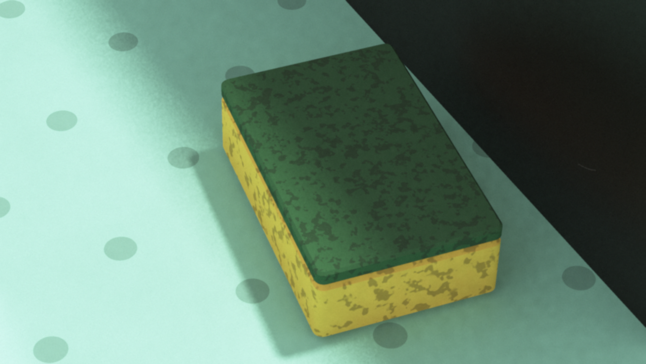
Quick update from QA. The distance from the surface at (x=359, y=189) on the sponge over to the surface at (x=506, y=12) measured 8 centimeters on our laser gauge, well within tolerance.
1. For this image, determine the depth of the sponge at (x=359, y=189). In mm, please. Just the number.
618
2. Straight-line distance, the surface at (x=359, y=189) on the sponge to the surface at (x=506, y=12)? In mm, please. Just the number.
80
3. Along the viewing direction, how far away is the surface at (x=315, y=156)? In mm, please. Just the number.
629
